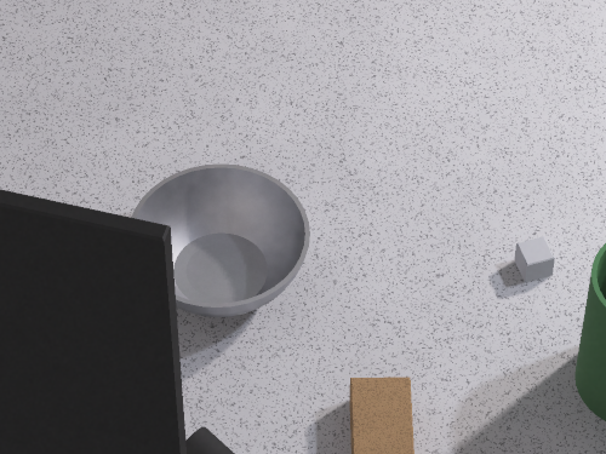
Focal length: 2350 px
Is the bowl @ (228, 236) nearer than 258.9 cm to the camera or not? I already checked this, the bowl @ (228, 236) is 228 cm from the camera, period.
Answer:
Yep
